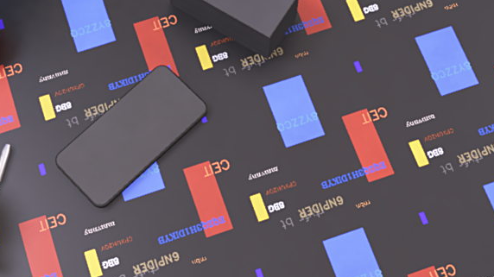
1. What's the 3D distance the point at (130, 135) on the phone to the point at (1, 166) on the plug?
13.4 cm
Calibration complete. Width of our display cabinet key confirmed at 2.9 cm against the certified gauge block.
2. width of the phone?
7.3 cm
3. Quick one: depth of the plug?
109.1 cm
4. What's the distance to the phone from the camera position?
110.2 cm
